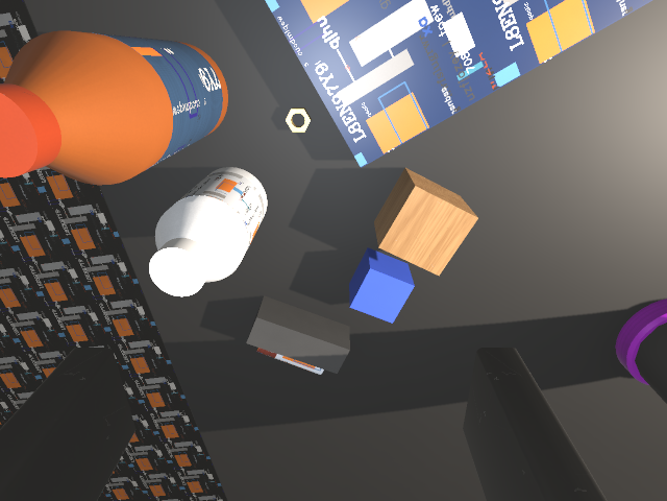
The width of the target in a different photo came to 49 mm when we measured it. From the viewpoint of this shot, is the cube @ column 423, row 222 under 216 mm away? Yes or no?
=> no
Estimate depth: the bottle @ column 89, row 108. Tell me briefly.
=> 163 mm.
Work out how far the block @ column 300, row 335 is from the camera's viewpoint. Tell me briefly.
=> That's 350 mm.
